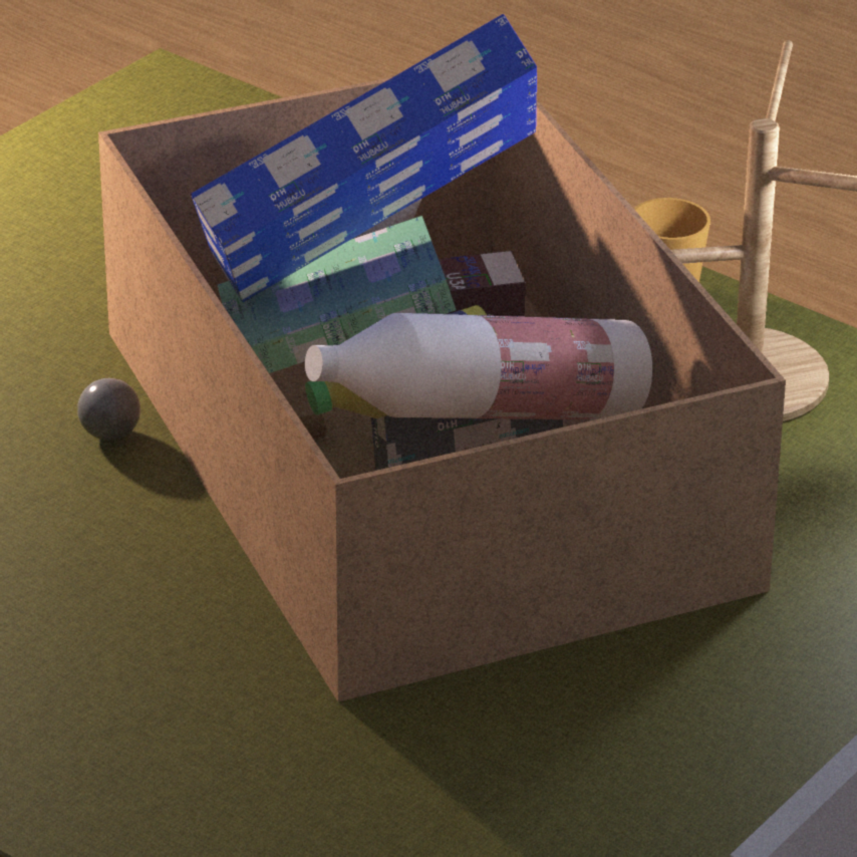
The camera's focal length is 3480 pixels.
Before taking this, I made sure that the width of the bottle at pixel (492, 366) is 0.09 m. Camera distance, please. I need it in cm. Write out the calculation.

Real size ~ 9.0 cm, as given
Opposite edges: (477, 418), (479, 316)
Size in the image = sqrt((479 - 477)**2 + (418 - 316)**2) = 102 px
Depth = focal length * real size / size in the image = 3480 * 9.0 / 102 = 307.1 cm
